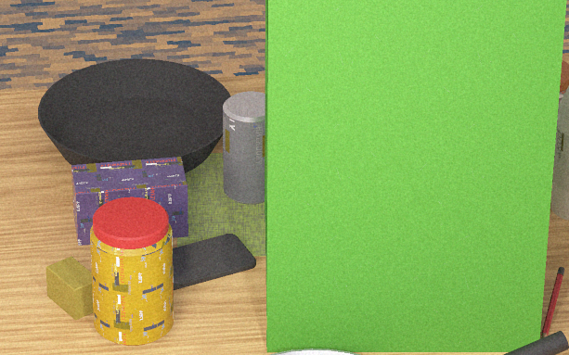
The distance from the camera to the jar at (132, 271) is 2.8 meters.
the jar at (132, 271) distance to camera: 2.8 meters
